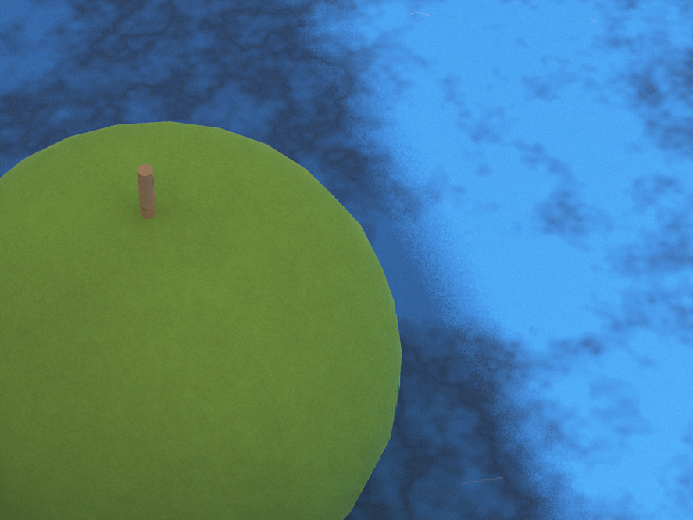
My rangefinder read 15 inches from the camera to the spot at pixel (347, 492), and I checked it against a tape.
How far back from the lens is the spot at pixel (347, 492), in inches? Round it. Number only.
15
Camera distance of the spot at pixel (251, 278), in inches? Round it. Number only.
14
